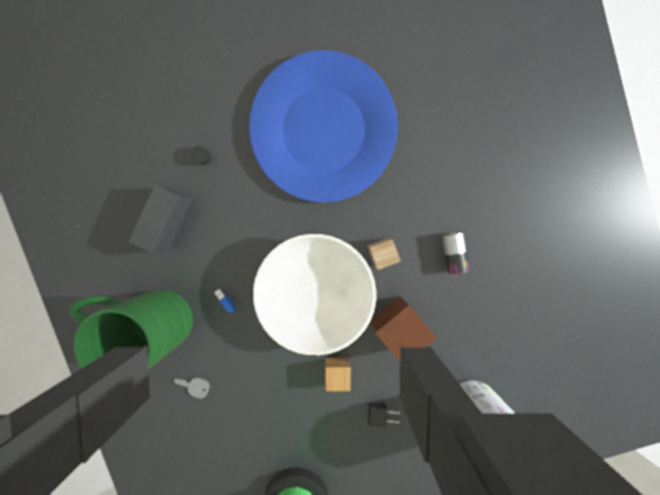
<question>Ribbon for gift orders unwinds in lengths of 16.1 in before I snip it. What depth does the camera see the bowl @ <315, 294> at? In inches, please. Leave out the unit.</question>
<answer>17.6</answer>
